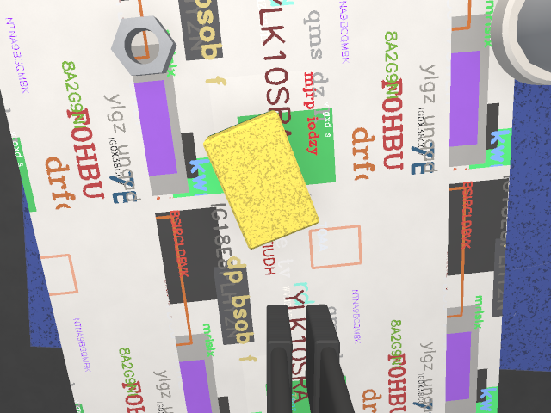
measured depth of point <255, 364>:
42 centimetres
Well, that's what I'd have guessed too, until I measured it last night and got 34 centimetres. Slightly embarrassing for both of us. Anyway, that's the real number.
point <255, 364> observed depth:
34 centimetres
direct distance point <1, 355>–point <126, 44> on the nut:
86.5 centimetres
